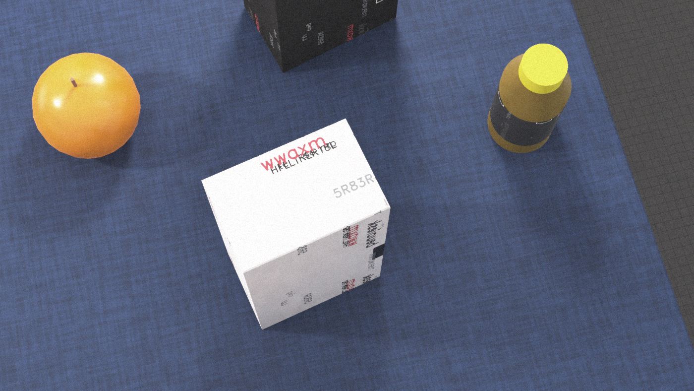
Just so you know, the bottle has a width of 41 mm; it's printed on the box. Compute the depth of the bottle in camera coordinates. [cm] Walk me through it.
True span ≈ 4.1 cm (your figure)
Opposite edges: (499, 83), (561, 112)
Span in pixels = √((561 - 499)² + (112 - 83)²) = 68 px
Focal length ≈ 1070 px
Depth = focal length × true span / span in pixels = 1070 × 4.1 / 68 = 64.5 cm
